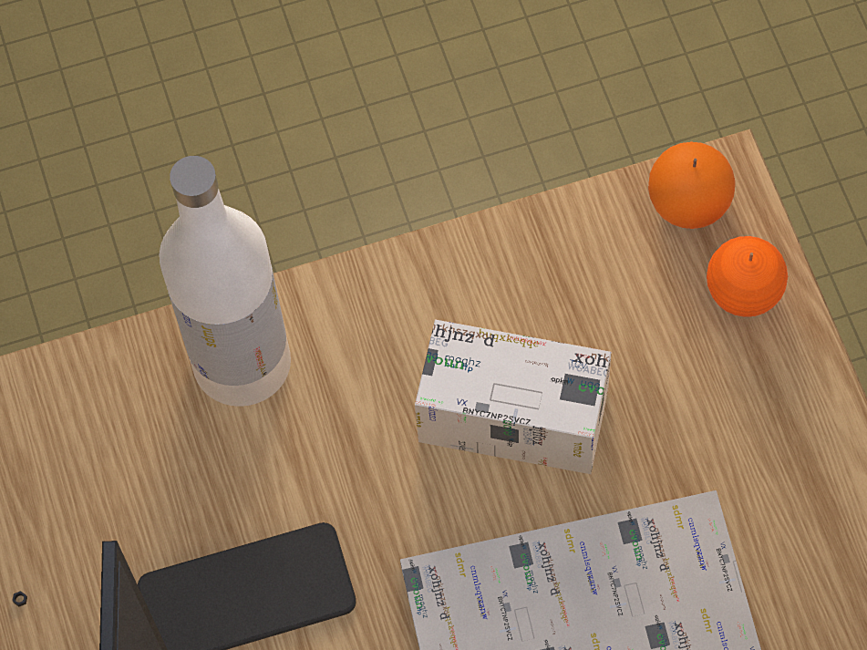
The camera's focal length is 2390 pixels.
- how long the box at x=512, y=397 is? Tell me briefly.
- Probably 0.14 m.
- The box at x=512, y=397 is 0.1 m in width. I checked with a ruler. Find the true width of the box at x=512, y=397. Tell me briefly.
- 0.1 m wide.
